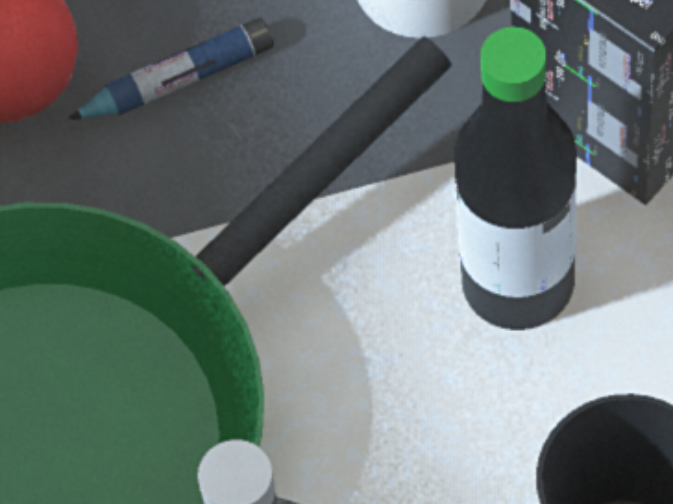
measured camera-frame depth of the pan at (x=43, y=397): 1.61 metres
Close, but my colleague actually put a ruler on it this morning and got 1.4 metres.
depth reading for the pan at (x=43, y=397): 1.4 metres
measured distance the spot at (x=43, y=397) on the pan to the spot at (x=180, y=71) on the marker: 0.17 metres
